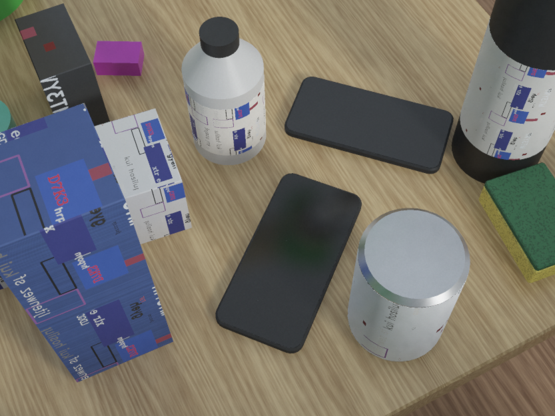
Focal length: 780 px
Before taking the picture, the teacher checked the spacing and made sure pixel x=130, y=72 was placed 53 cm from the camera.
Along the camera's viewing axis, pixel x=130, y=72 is 53 cm out.
